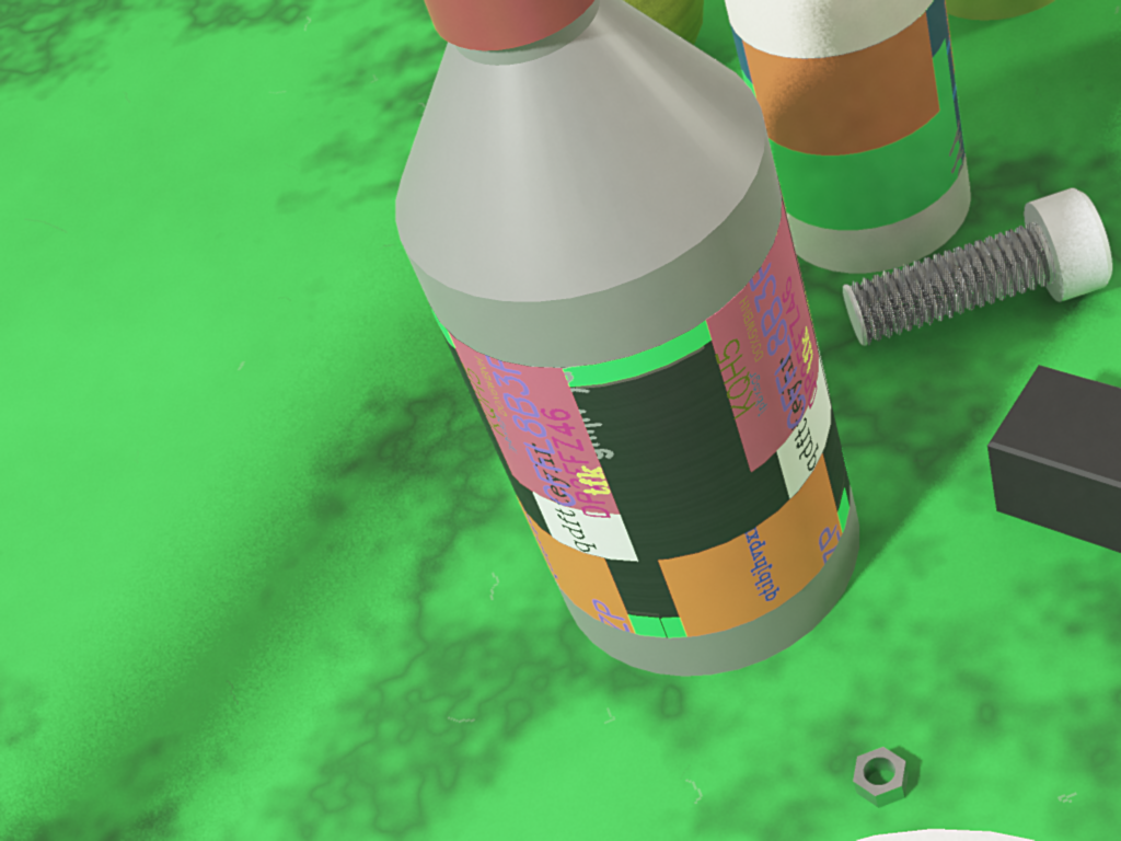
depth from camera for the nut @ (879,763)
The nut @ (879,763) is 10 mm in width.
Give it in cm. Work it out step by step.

True size ≈ 1.0 cm (your figure)
Opposite edges: (855, 786), (905, 767)
Size in the image = √((905 - 855)² + (786 - 767)²) = 53 px
Focal length ≈ 1760 px
Depth = focal length × true size / size in the image = 1760 × 1.0 / 53 = 33.2 cm
